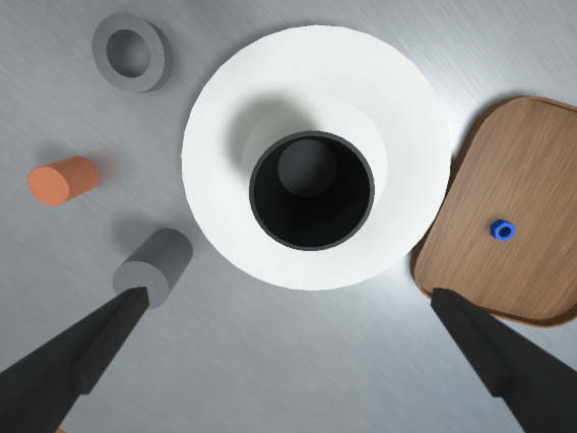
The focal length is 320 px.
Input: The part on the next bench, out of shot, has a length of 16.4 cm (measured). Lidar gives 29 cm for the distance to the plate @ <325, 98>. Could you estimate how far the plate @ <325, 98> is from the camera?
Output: 29 cm.
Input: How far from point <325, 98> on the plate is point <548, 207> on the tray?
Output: I get 24.9 cm.
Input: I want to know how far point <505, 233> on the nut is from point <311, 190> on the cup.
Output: It comes to 20.3 cm.
